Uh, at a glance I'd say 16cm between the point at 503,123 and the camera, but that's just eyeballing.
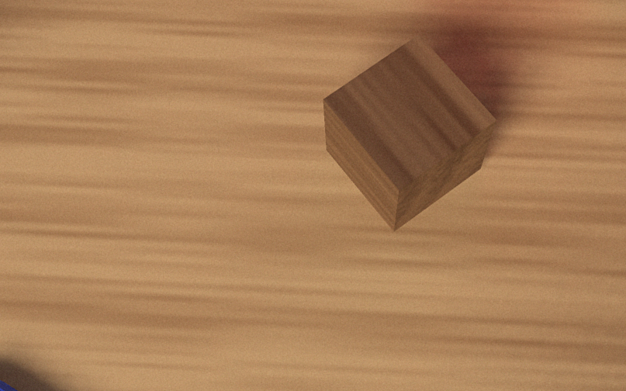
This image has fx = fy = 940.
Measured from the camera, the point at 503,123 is 27cm away.
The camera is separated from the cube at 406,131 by 23cm.
